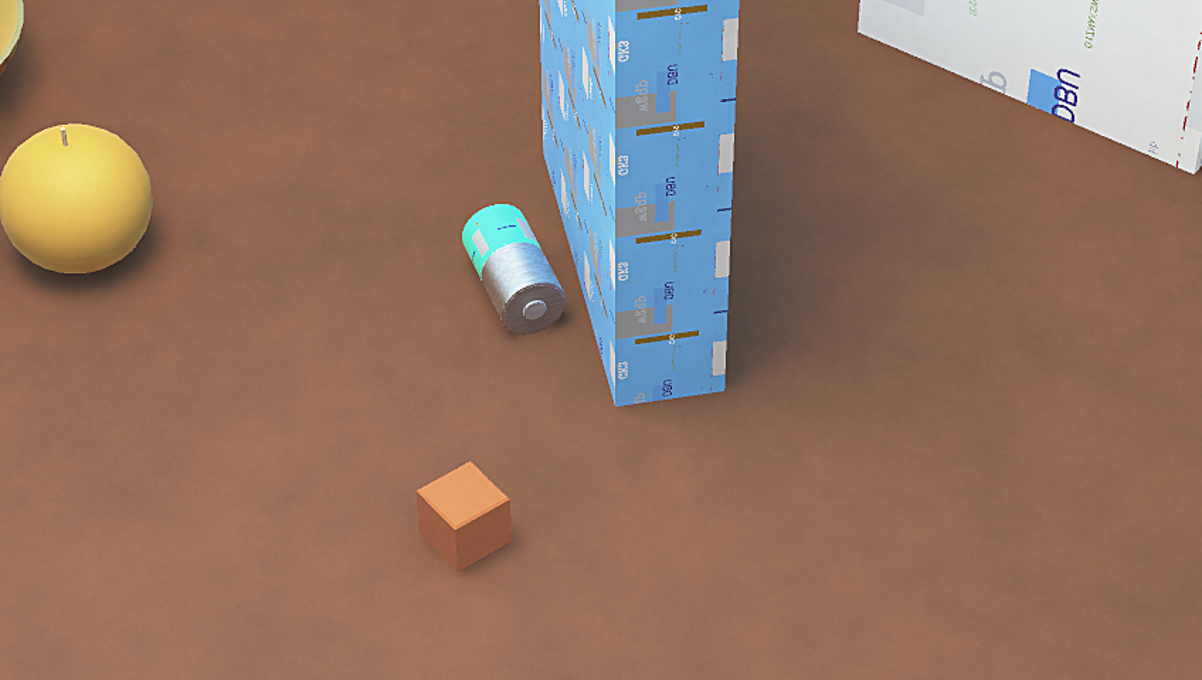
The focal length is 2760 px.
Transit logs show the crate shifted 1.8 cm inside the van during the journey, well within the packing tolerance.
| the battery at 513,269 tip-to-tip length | 7 cm |
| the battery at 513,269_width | 3 cm |
